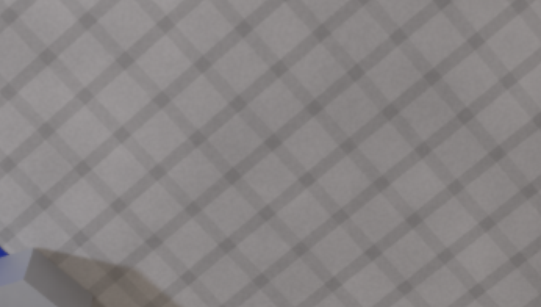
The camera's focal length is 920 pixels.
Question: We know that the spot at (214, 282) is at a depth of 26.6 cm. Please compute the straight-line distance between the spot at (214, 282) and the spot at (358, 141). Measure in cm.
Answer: About 5.7 cm

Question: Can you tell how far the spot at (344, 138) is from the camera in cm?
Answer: About 25.6 cm

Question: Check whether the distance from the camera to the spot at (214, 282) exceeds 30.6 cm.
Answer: No

